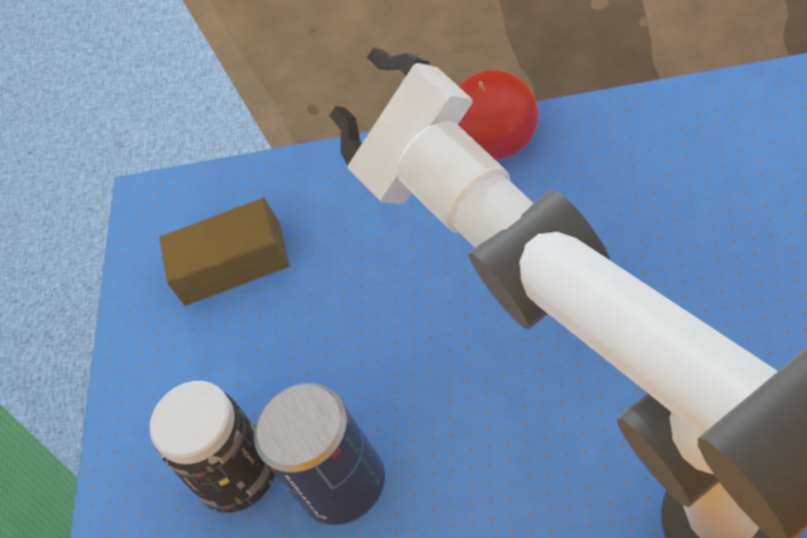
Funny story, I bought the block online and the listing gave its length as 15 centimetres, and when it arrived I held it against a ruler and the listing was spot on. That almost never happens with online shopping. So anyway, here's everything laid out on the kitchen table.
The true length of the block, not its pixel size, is 15 centimetres.
